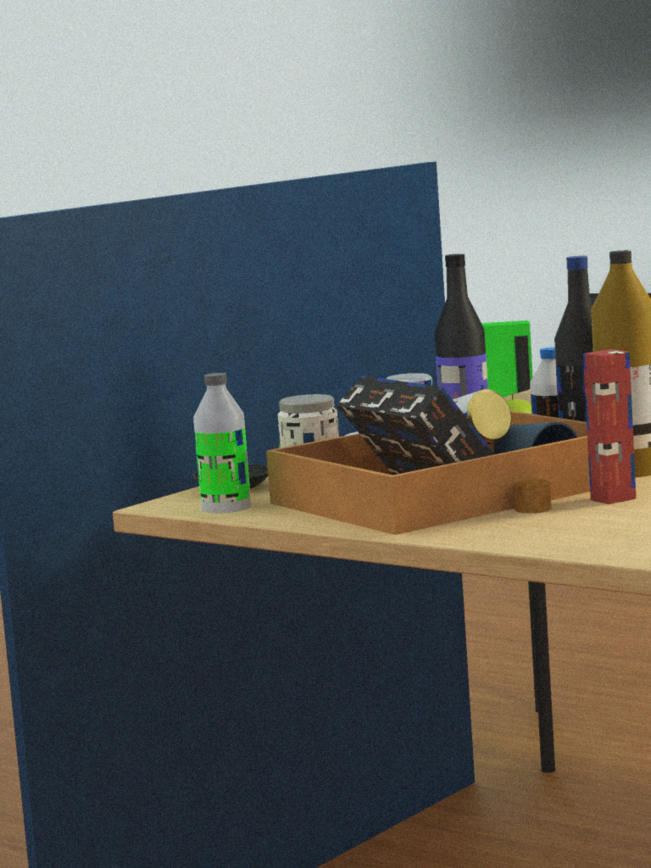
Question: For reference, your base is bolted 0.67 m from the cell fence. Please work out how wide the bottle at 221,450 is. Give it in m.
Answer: 0.07

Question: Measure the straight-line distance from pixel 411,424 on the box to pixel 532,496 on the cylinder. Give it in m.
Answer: 0.19

